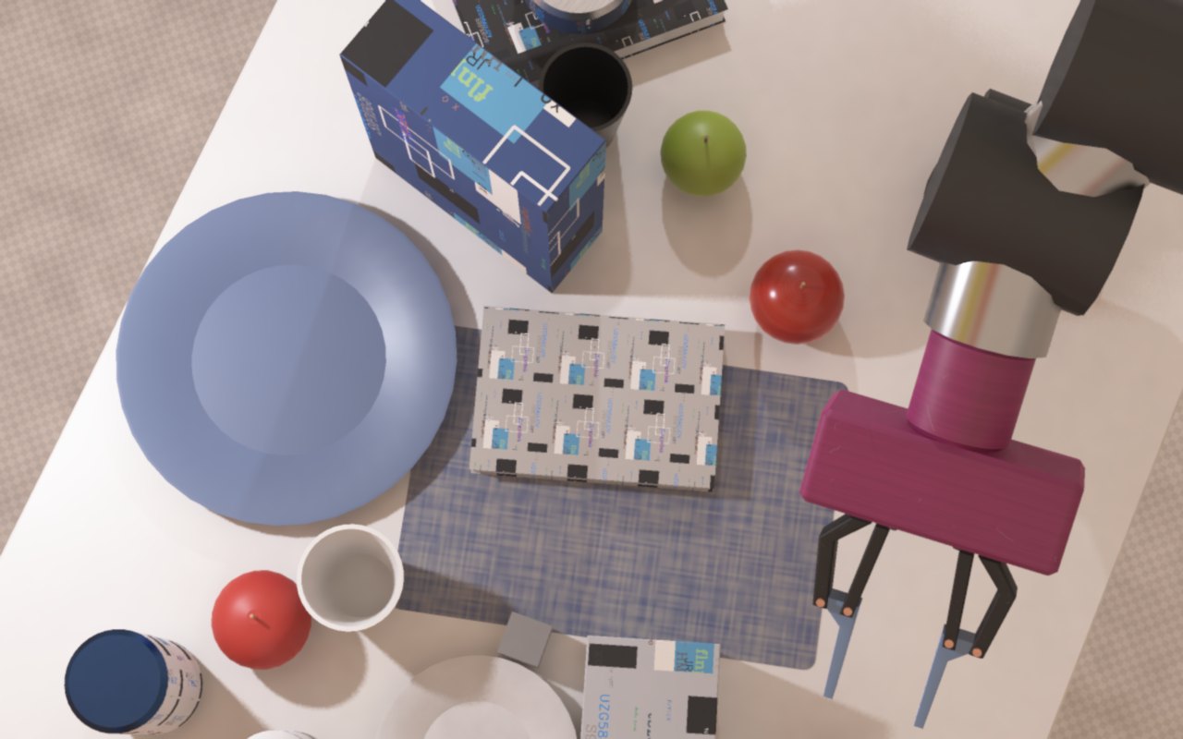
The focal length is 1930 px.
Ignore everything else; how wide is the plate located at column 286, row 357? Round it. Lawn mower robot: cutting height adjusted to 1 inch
~9 inches
